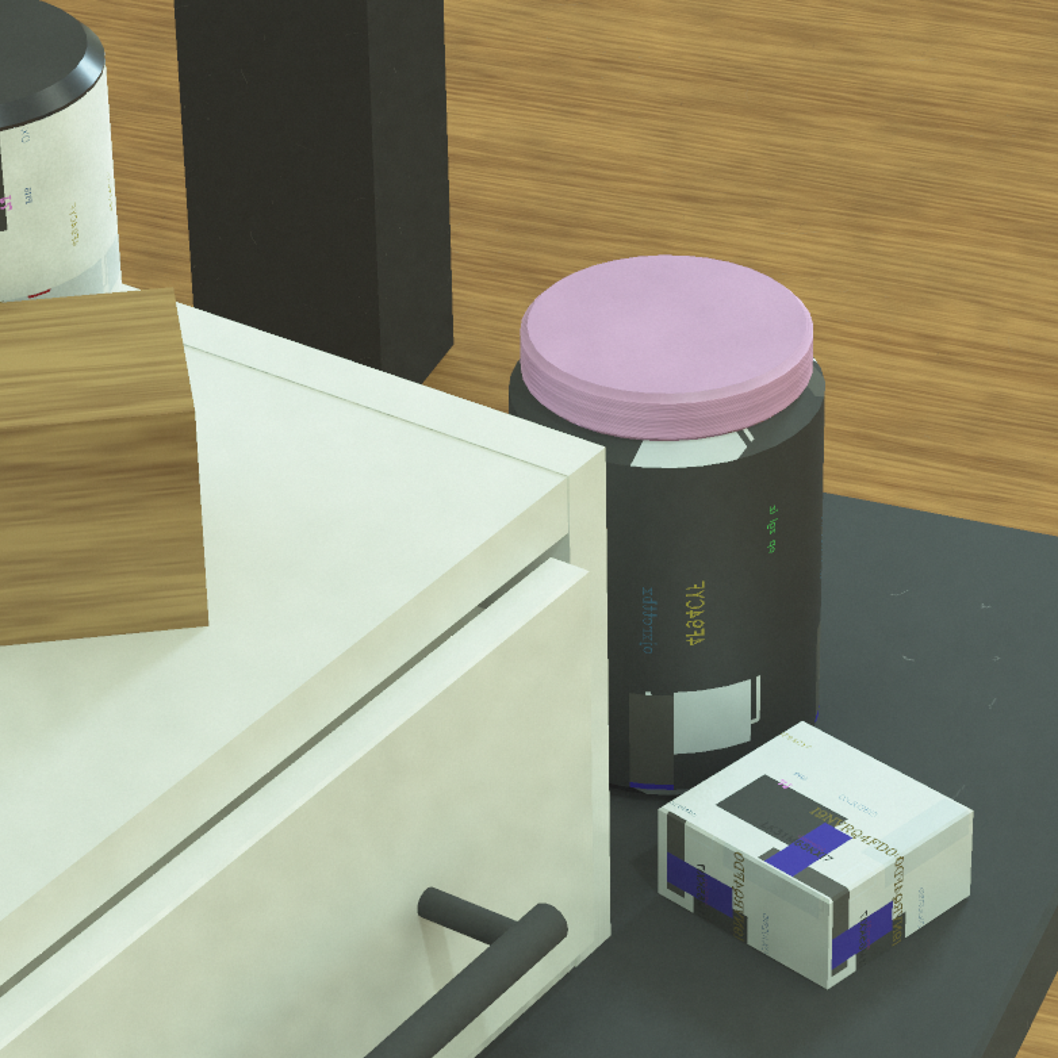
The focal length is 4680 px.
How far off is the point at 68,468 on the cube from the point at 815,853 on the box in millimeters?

Approximately 262 millimeters.

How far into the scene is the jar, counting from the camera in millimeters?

Approximately 1264 millimeters.

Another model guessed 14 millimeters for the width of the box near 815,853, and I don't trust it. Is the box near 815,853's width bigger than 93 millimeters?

No.

